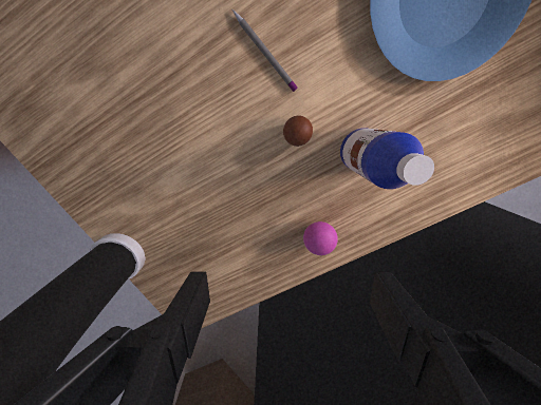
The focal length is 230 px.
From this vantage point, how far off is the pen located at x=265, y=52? Roughly 320 mm from the viewpoint.
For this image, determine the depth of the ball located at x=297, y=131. 323 mm from the camera.
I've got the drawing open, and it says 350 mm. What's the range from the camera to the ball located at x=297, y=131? 350 mm, going by the figure you gave.
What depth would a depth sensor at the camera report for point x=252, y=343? Depth: 1775 mm.
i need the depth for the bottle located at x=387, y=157 The depth is 275 mm.
